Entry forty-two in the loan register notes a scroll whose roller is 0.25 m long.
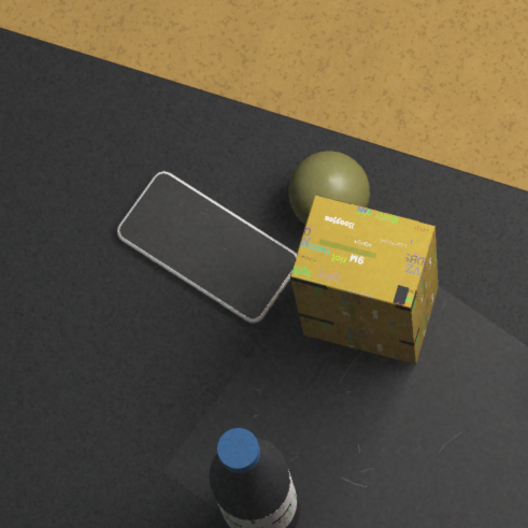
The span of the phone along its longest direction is 0.14 m.
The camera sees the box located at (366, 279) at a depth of 2.04 m.
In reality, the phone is 0.07 m wide.
